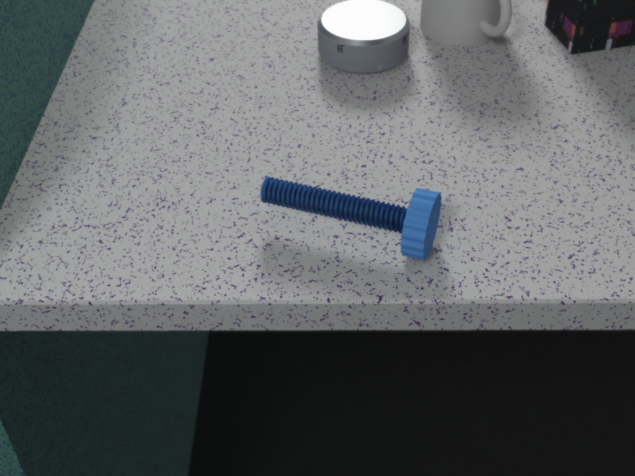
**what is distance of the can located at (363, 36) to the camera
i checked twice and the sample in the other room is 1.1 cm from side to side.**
Approx. 76.6 cm.

